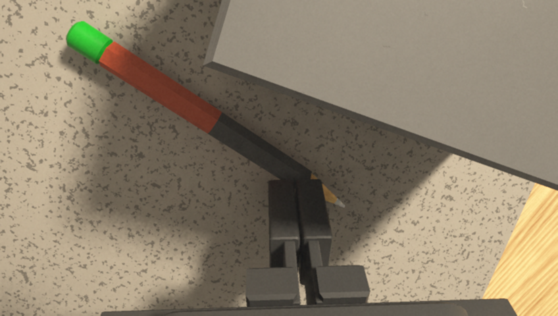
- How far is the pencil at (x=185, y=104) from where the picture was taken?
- The camera is separated from the pencil at (x=185, y=104) by 12.1 centimeters.
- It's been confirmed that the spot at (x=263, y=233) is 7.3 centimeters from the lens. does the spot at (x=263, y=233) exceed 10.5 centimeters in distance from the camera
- no
